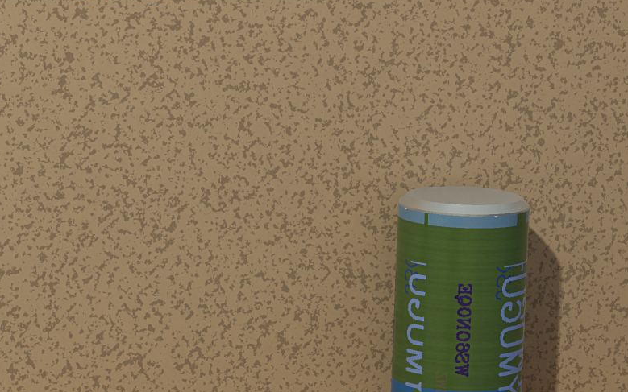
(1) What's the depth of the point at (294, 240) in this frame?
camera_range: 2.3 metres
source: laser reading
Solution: 2.3 metres
